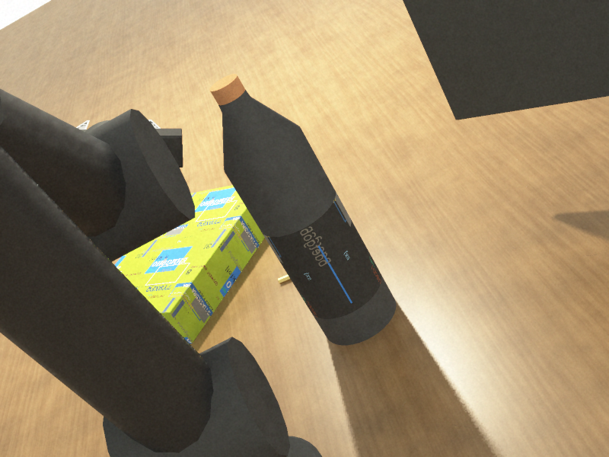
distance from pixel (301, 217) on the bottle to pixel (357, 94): 698 mm.
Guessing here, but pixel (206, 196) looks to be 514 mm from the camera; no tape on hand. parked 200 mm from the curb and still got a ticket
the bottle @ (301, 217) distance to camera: 819 mm.
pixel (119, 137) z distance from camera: 668 mm.
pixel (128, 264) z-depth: 1208 mm.
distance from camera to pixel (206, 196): 1276 mm.
